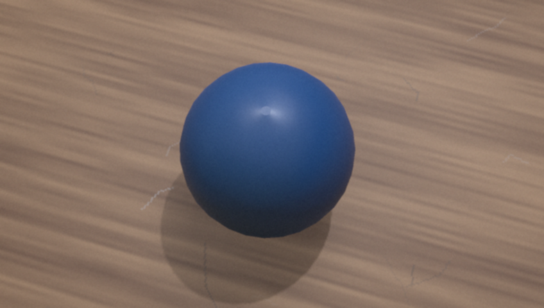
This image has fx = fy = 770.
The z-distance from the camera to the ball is 22 cm.
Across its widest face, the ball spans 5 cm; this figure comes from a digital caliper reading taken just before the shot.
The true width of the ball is 5 cm.
